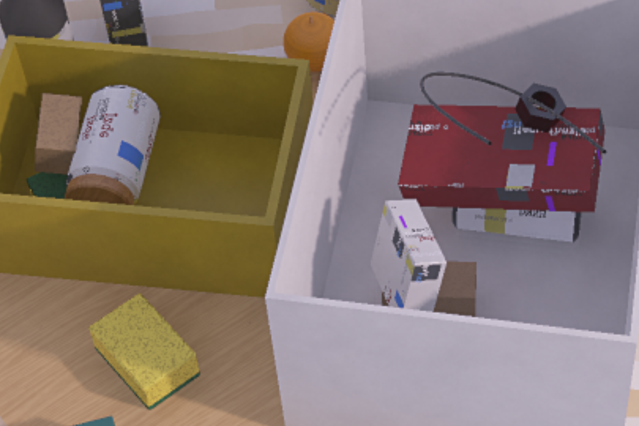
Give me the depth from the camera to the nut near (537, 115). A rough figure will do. Approximately 1.6 meters
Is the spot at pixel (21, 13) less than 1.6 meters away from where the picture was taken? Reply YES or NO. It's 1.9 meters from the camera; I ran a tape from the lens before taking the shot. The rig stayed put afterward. NO
